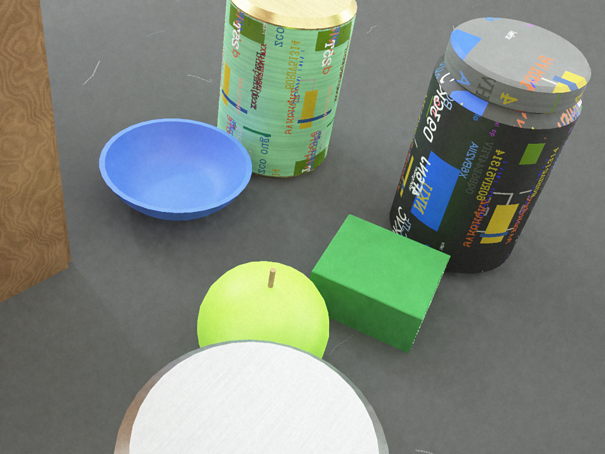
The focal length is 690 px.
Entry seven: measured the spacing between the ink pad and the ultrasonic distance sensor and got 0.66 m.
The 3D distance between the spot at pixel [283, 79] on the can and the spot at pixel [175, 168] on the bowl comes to 0.09 m.
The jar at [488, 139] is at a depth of 0.33 m.
